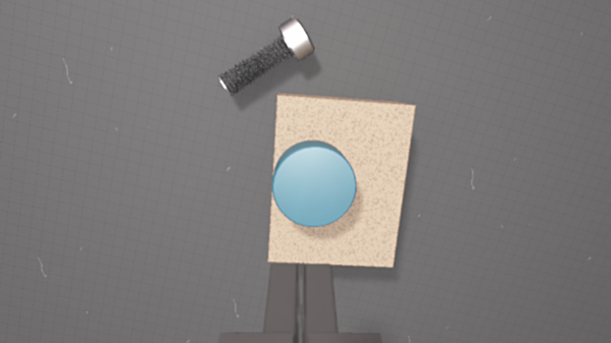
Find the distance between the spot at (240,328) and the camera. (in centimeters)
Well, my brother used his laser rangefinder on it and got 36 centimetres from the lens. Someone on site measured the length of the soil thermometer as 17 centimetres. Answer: 36 centimeters
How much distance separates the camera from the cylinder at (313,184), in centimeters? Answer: approximately 25 centimeters
